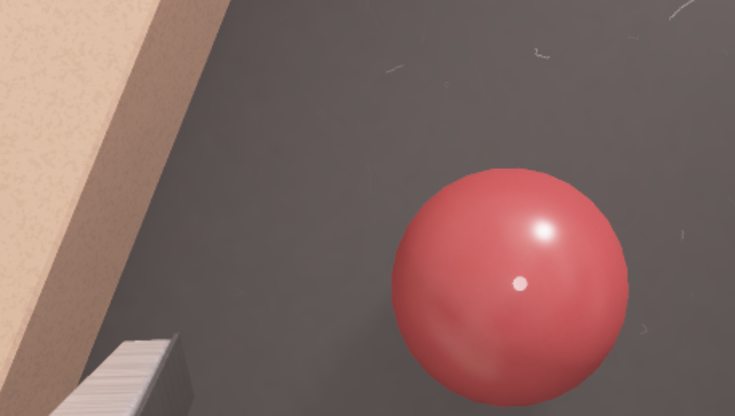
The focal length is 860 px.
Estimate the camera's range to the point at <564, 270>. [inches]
Approximately 5.3 in.
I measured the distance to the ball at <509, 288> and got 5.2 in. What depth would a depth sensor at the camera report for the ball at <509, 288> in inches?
5.2 in.
